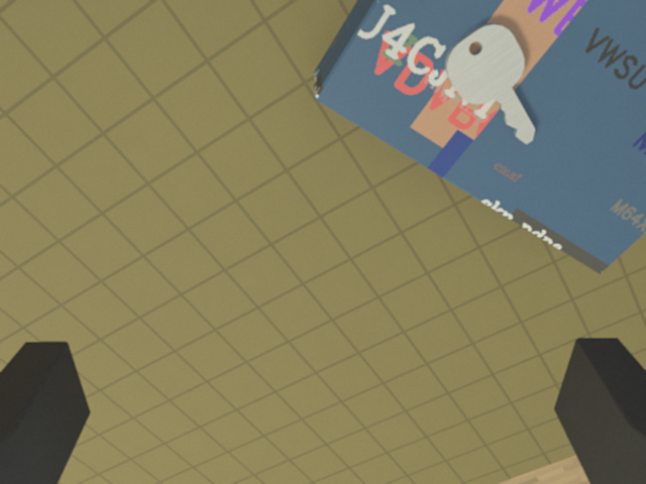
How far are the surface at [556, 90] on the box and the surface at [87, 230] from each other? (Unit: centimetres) ~19.4 cm
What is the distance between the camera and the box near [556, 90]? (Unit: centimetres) 17.1 cm, roughly.
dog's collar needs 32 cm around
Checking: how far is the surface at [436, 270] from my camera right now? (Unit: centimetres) 25 cm, roughly.
